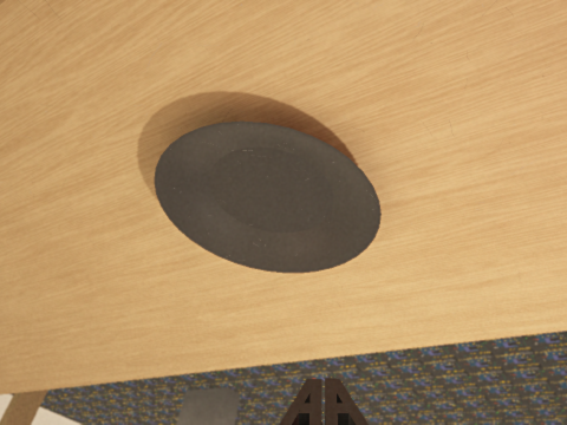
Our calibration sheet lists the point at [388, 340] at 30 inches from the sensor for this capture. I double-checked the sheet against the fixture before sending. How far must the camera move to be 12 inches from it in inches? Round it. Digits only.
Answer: 18
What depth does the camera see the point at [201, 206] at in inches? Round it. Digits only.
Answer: 22
